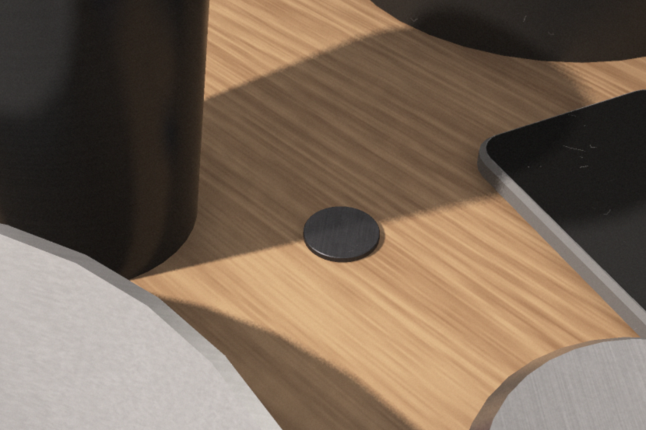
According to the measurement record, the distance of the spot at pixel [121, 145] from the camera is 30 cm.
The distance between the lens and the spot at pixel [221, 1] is 49.5 cm.
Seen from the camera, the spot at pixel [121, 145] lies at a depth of 30 cm.
